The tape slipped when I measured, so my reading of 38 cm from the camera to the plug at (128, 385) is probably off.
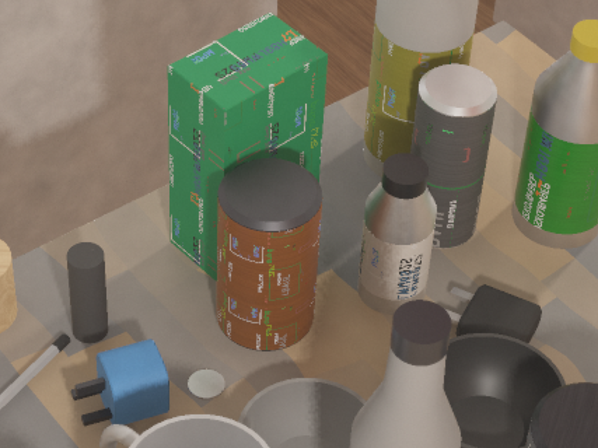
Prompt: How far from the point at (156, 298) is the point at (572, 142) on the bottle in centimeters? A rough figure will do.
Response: They're about 30 cm apart.

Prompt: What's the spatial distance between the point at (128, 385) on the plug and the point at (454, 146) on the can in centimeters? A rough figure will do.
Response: It's about 27 cm.

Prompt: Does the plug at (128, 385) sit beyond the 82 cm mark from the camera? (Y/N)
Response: Y

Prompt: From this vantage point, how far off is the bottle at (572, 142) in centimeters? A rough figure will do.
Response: The bottle at (572, 142) sits about 116 cm away.

